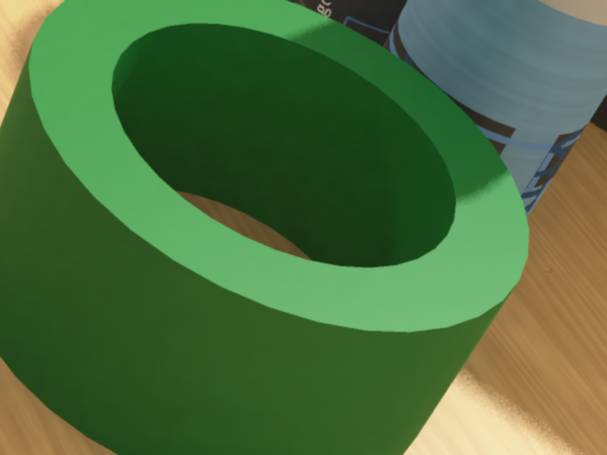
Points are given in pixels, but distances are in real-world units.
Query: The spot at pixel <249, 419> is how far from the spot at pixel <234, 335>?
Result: Approximately 0.8 inches.
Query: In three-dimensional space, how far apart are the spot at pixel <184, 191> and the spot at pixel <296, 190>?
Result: Roughly 1.1 inches.
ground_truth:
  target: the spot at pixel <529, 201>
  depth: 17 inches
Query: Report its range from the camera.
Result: 17 inches from the camera.
